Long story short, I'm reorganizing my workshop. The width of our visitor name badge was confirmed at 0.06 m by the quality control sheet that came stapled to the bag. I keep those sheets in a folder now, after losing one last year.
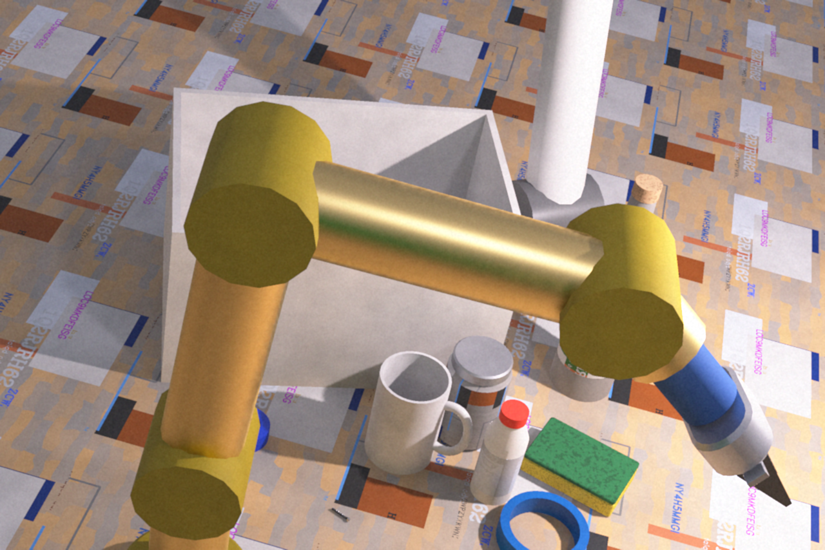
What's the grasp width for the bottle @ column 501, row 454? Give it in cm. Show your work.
Distance ≈ 148.3 cm
Endpoints: (481, 445), (522, 458)
Size in the image = √((522 − 481)² + (458 − 445)²) = 43 px
Focal length ≈ 1410 px
Real size = distance × size in the image / focal length = 148.3 × 43 / 1410 = 4.5 cm
